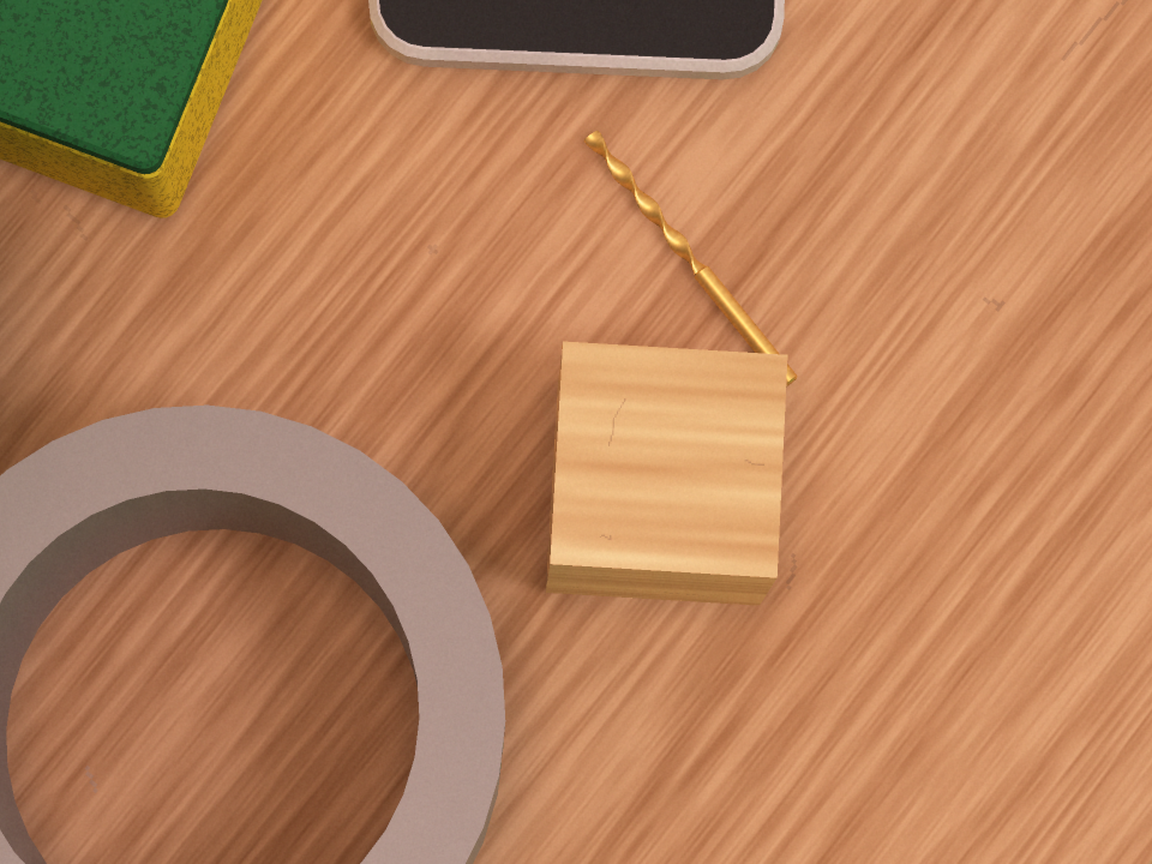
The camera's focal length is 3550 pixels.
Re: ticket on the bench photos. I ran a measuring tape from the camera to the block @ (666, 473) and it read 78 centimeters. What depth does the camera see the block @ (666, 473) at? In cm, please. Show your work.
Distance = 78.0 cm (your figure)
There's nothing to calculate: the depth is 78.0 cm.
